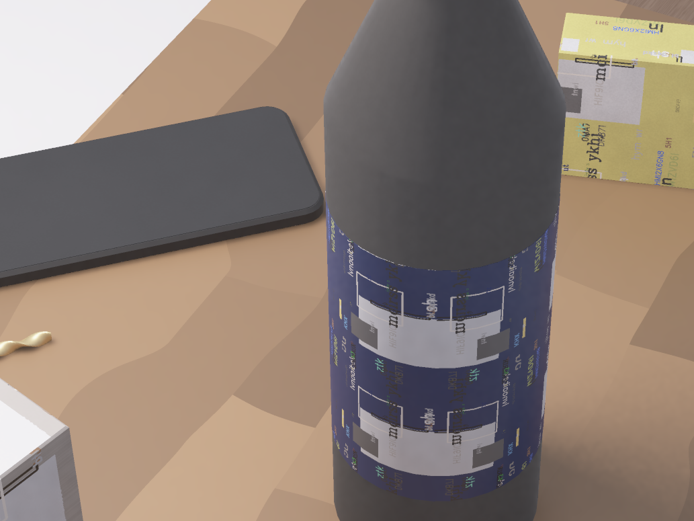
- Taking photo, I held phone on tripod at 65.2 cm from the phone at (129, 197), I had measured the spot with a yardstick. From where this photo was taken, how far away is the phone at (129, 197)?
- 65.2 cm
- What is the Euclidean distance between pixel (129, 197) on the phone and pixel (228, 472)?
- 11.2 cm
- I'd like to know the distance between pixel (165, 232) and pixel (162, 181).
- 2.4 cm
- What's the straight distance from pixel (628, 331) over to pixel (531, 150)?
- 16.2 cm
